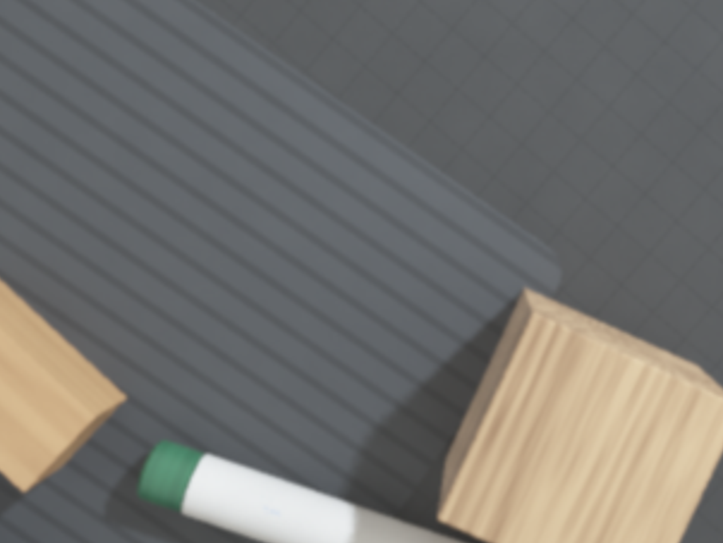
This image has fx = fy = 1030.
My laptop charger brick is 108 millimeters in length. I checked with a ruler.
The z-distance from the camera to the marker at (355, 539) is 290 millimeters.
